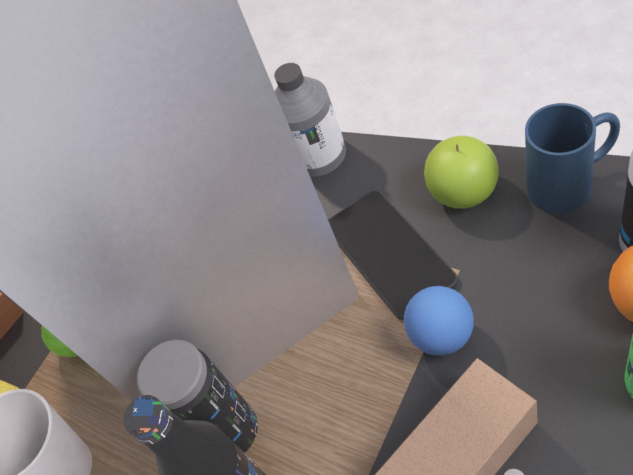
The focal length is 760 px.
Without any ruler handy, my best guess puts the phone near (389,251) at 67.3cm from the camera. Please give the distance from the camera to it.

The camera is 82.7cm from the phone near (389,251).

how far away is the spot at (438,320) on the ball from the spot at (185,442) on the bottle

About 26.4cm, straight-line.

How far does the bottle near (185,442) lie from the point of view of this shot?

The bottle near (185,442) sits about 56.5cm away.

